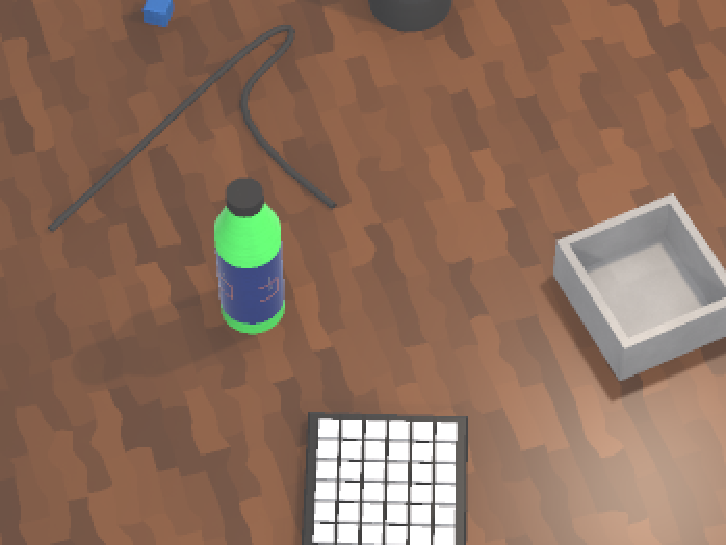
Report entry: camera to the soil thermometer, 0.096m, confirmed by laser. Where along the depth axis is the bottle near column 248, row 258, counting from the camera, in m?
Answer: 2.07m
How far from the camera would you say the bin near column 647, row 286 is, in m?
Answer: 2.19m
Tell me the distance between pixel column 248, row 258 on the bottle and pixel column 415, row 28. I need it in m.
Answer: 0.36m
